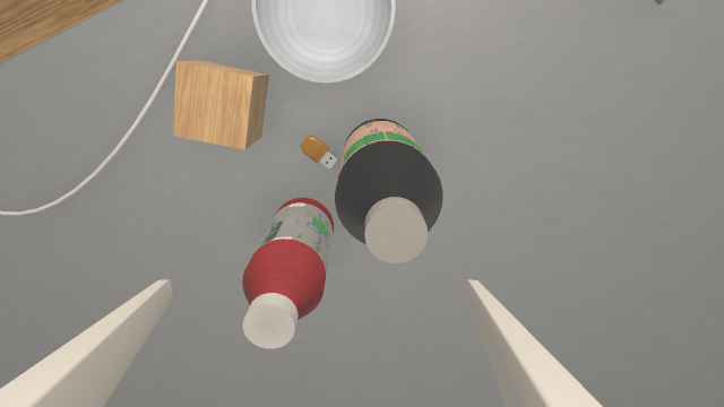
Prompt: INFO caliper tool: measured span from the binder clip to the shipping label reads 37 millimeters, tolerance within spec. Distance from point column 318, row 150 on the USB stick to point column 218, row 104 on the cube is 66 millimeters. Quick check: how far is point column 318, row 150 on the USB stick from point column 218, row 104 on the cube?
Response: 66 millimeters

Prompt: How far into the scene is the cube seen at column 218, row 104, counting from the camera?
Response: 213 millimeters

